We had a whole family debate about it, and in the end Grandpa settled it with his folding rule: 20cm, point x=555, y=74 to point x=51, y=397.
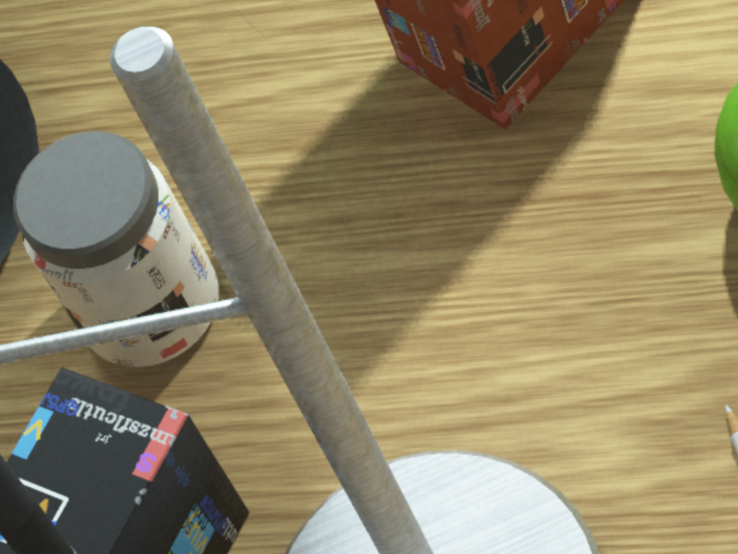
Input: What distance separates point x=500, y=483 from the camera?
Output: 81cm
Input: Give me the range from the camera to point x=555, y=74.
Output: 88.5cm
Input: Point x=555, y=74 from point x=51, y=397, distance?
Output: 20cm
